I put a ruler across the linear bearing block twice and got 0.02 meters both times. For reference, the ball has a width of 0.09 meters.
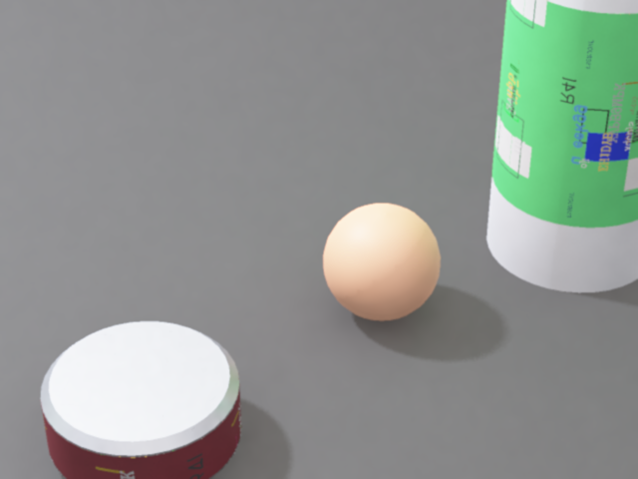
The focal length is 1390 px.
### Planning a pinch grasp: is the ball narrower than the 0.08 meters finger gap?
No.

